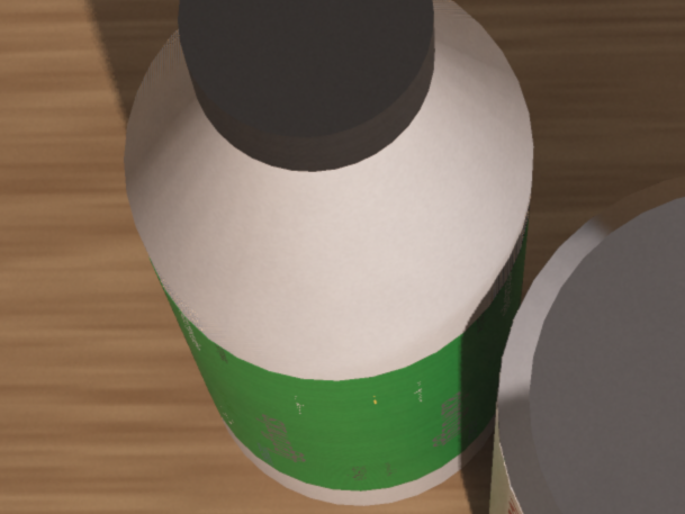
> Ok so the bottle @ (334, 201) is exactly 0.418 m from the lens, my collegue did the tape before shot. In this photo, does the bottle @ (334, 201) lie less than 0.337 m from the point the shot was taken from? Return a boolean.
false
